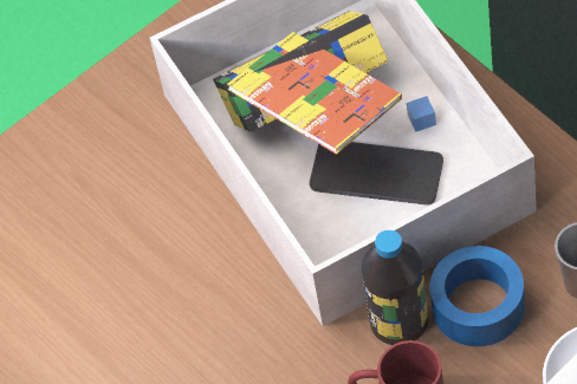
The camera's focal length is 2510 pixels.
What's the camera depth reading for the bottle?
286 centimeters
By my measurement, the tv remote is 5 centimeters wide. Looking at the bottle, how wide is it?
7 centimeters
